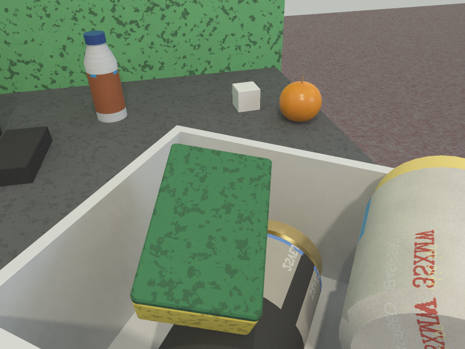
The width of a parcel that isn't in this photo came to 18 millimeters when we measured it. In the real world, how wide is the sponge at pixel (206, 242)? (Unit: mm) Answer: 60 millimeters
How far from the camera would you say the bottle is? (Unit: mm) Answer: 544 millimeters
